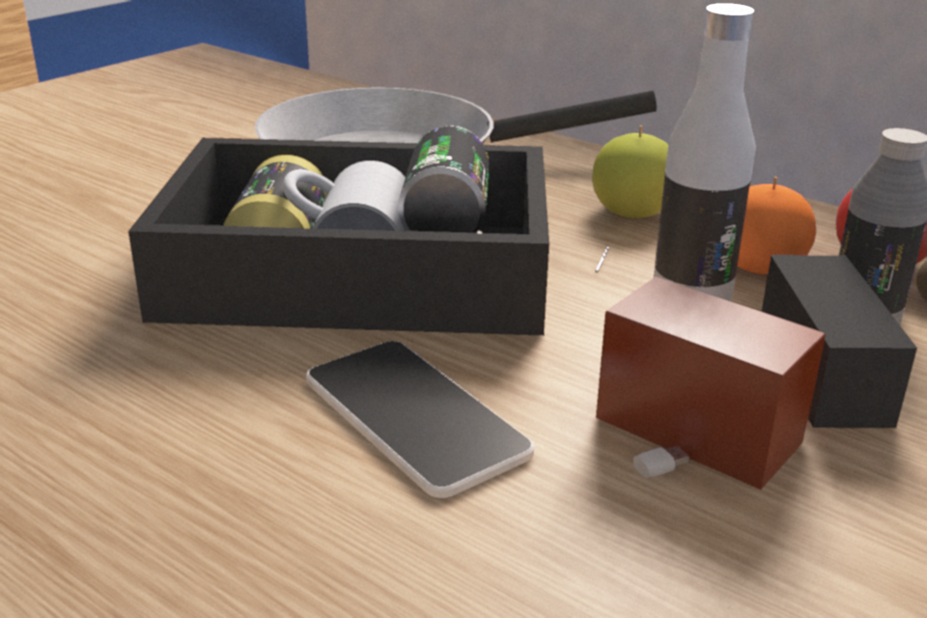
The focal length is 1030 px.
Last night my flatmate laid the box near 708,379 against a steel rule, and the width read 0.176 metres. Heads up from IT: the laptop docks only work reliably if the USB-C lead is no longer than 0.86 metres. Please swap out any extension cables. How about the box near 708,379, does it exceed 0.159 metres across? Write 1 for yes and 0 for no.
1

